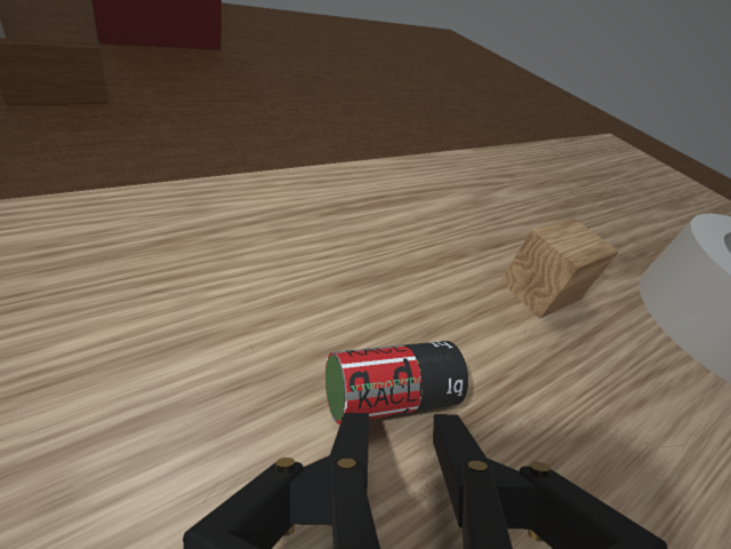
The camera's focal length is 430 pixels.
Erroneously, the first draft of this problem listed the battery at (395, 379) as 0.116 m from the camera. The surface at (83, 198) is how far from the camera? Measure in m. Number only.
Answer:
0.219
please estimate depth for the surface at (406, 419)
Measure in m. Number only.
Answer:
0.17
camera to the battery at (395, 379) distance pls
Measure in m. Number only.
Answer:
0.153
